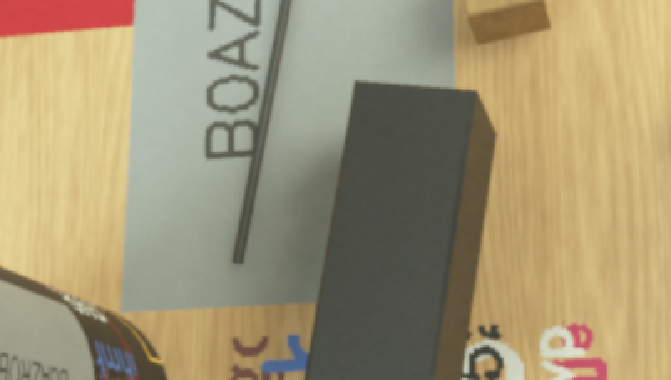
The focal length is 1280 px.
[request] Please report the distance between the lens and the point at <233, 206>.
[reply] 0.384 m
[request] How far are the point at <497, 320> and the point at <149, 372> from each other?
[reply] 0.097 m
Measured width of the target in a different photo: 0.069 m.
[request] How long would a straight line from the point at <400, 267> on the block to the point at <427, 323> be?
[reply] 0.016 m
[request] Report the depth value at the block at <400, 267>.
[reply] 0.324 m
